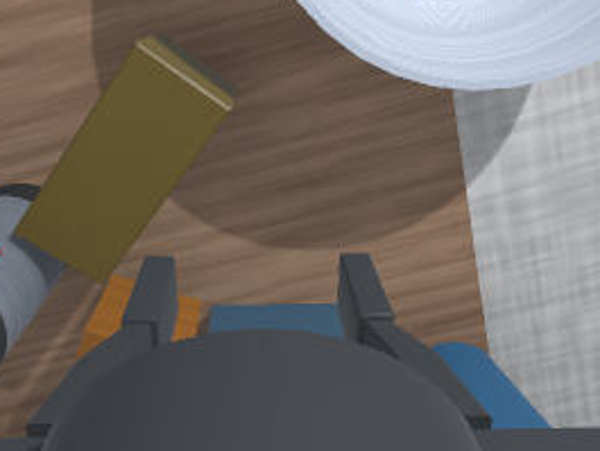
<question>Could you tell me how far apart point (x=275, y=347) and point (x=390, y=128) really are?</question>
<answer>0.16 meters</answer>
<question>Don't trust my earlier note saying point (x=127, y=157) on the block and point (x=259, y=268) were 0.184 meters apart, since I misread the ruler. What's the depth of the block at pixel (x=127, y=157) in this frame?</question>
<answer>0.156 meters</answer>
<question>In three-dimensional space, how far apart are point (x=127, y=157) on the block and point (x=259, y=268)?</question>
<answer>0.095 meters</answer>
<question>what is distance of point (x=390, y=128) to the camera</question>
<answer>0.209 meters</answer>
